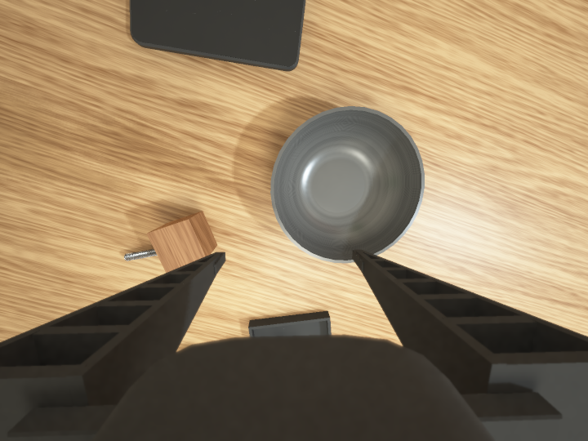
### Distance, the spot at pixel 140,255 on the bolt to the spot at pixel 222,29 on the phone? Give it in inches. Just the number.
9.1

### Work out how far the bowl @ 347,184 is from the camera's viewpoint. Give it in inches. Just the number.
10.1

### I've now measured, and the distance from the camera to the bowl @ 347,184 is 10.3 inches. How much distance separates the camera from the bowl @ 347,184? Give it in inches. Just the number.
10.3

